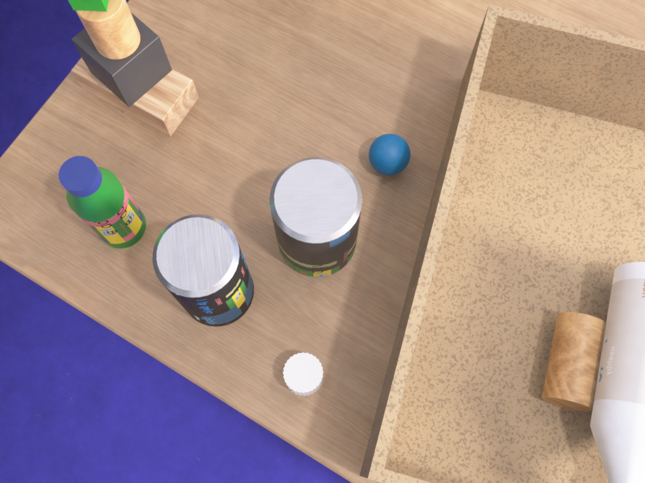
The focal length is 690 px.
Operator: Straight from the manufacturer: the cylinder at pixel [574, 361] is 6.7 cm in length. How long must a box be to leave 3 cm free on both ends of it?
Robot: 12.7 cm
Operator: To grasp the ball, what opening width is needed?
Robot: 3.2 cm
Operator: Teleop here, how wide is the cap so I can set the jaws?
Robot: 2.8 cm
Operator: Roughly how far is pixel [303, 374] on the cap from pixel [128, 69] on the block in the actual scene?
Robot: 26 cm
